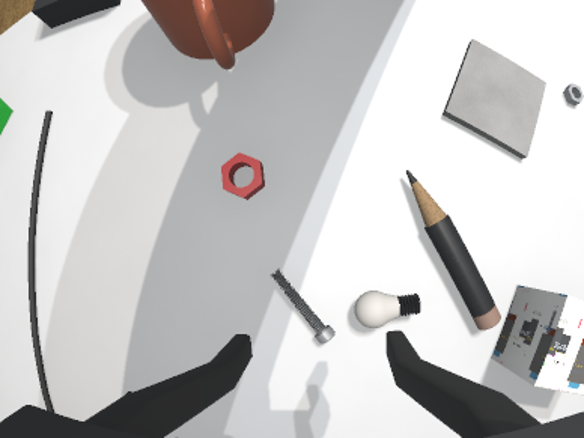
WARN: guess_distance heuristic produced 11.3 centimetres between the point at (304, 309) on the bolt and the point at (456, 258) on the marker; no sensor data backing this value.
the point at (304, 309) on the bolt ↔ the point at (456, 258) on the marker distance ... 10.2 centimetres.
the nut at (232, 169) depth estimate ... 22.9 centimetres.
